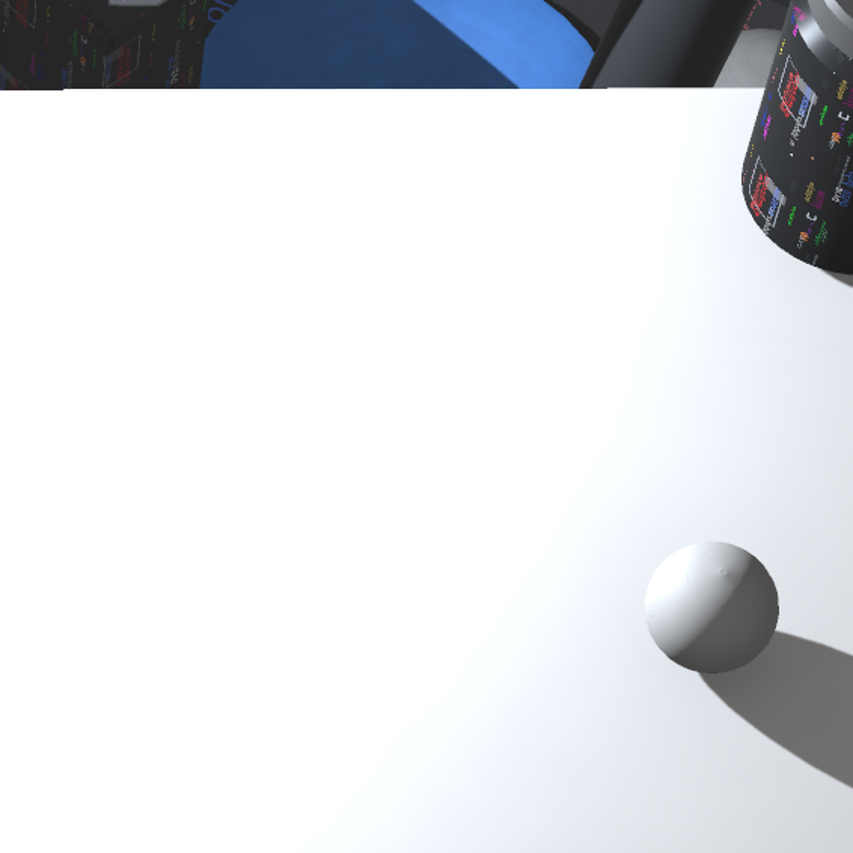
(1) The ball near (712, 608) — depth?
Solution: approximately 1.24 metres
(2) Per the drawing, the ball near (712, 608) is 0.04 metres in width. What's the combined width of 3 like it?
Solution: 0.12 metres
